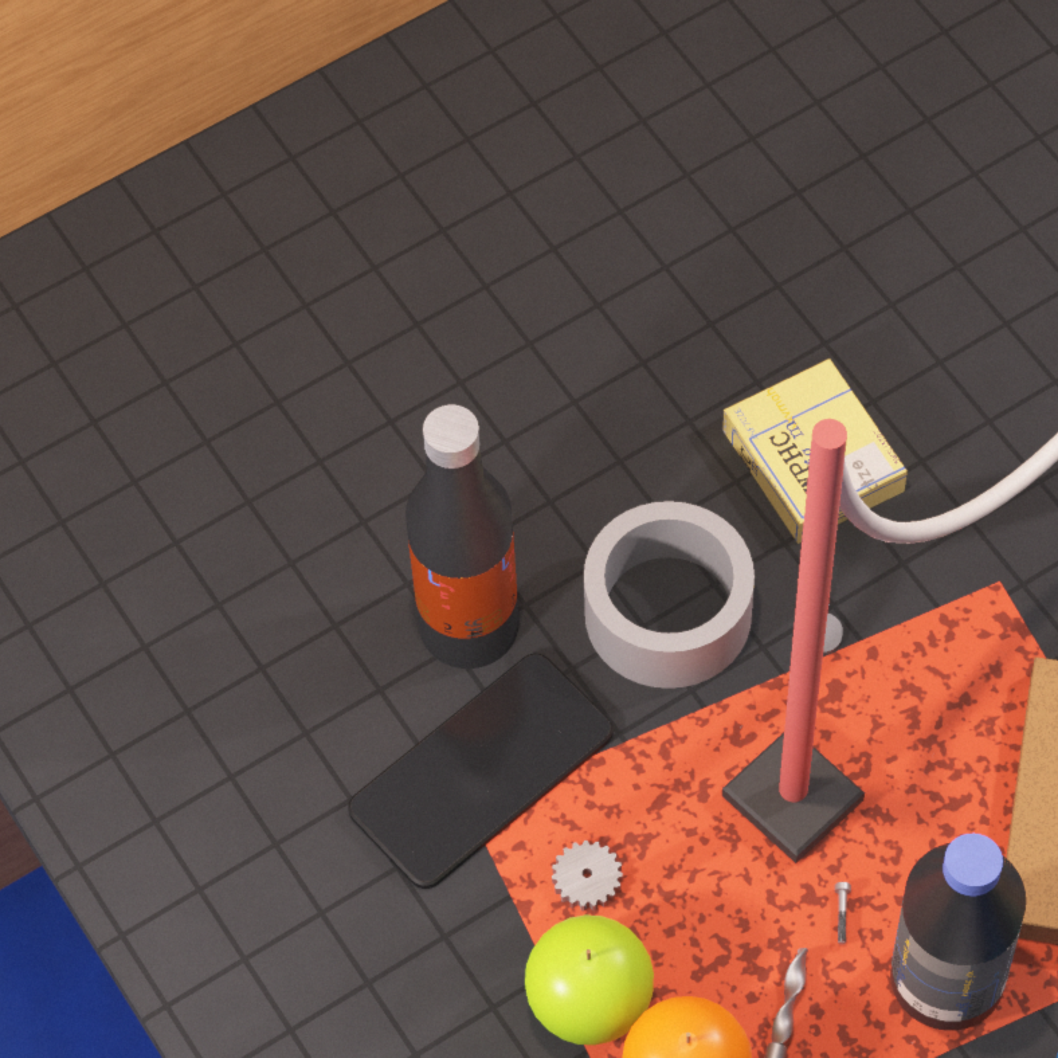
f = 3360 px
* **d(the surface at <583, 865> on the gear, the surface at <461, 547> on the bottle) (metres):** 0.2
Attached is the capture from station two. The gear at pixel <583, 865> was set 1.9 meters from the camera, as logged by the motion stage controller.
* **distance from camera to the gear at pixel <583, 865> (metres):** 1.9
